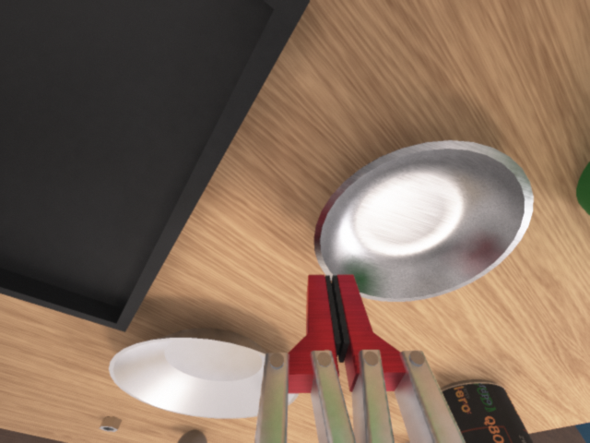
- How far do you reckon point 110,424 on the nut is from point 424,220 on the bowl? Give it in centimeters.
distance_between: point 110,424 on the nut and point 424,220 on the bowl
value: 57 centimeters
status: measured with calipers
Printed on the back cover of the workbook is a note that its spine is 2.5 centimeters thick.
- The stated value is 57 centimeters.
